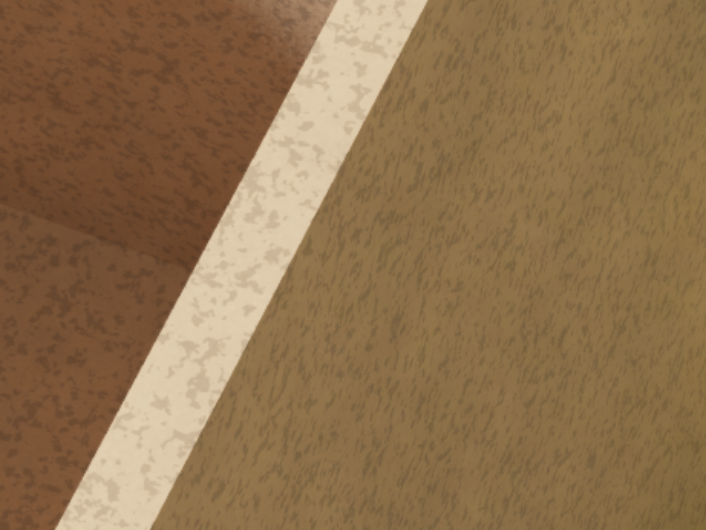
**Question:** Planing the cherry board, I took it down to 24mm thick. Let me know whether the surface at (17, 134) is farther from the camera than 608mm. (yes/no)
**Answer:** yes

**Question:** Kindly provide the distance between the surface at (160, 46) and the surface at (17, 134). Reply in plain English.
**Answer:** Roughly 41mm in a straight line.

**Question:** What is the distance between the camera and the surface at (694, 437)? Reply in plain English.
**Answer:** 832mm from the camera.

